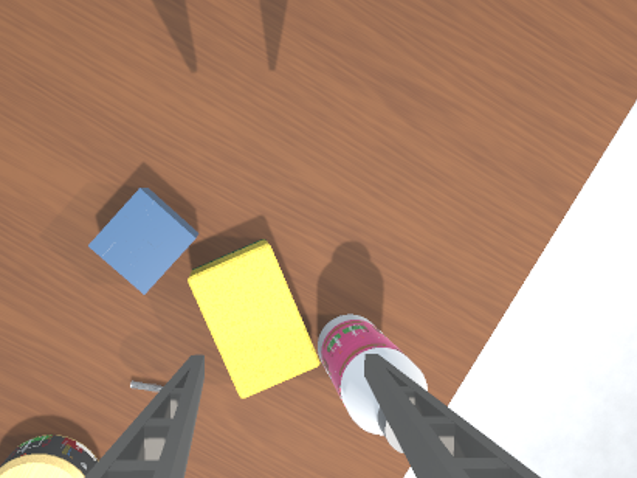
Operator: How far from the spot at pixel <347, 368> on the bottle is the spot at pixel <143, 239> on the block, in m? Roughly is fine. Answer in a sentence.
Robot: Measured in 3D, the distance from the spot at pixel <143, 239> on the block to the spot at pixel <347, 368> on the bottle is 0.17 m.
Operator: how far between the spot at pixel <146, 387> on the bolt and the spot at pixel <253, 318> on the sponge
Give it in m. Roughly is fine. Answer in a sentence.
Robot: Taking depth into account, the spot at pixel <146, 387> on the bolt and the spot at pixel <253, 318> on the sponge are 0.11 m apart.
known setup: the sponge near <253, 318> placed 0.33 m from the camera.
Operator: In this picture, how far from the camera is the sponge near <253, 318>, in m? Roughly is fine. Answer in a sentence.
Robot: Measured from the camera, the sponge near <253, 318> is 0.33 m away.
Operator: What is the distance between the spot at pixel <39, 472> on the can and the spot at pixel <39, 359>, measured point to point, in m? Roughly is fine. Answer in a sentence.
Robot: Taking depth into account, the spot at pixel <39, 472> on the can and the spot at pixel <39, 359> are 0.08 m apart.
